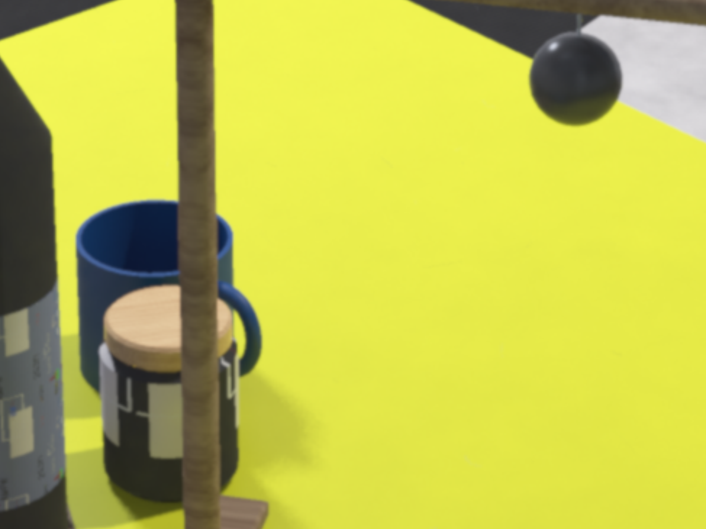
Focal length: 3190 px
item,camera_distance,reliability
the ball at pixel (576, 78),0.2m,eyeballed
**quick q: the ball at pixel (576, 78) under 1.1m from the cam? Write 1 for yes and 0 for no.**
0

